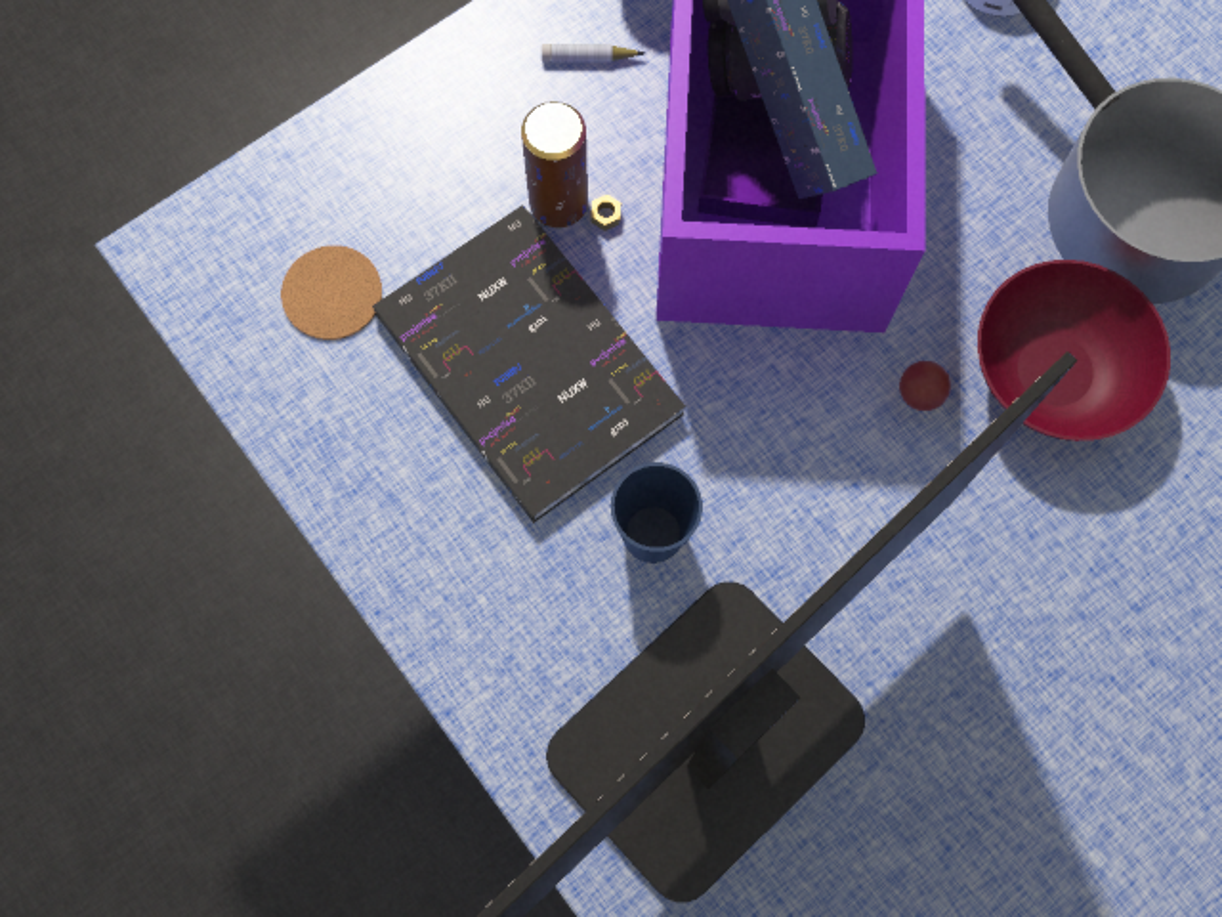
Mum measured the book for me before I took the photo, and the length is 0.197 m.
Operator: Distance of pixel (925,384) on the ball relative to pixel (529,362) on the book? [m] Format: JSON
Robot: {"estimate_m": 0.277}
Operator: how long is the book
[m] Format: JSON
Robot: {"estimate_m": 0.197}
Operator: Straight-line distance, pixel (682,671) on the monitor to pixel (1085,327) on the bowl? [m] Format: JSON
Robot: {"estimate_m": 0.386}
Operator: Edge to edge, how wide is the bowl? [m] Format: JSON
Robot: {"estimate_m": 0.13}
